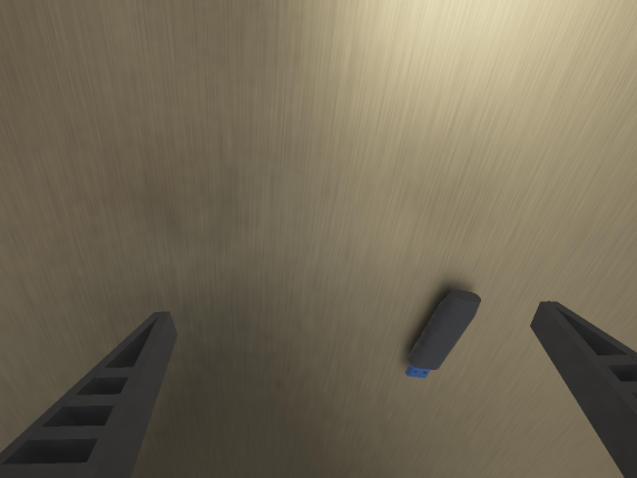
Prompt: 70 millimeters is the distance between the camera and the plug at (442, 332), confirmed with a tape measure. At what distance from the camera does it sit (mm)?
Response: 70 millimeters

